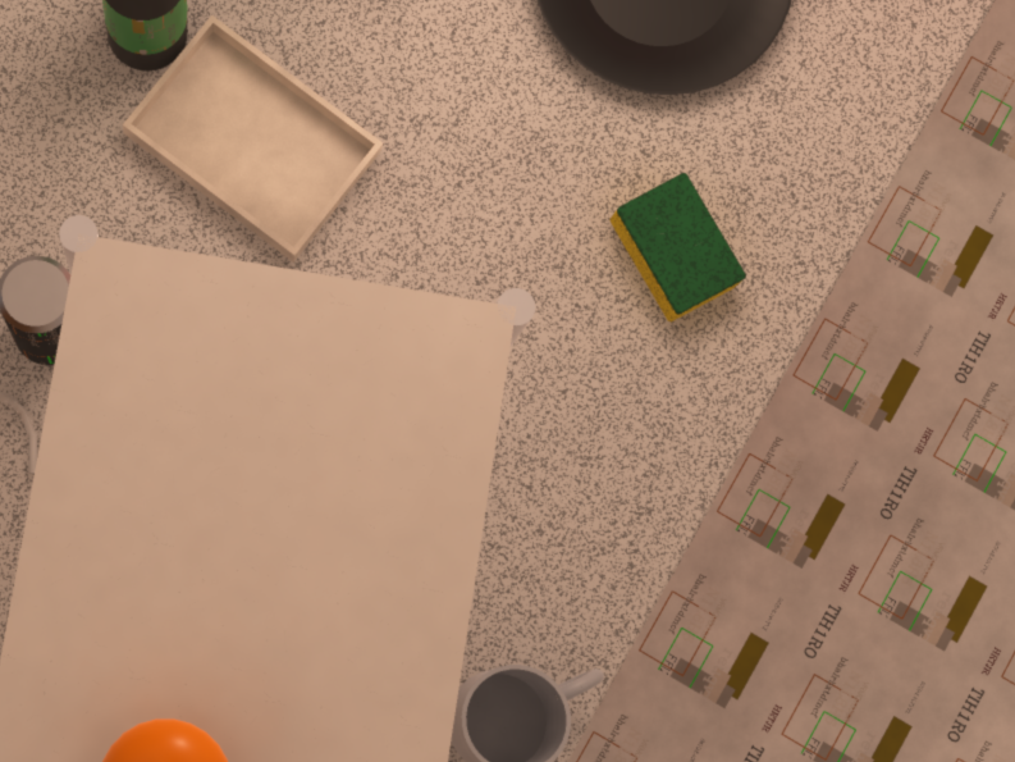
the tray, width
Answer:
Approx. 16 centimeters
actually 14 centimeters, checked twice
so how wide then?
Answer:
14 centimeters
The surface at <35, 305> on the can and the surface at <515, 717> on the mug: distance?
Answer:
Approx. 39 centimeters
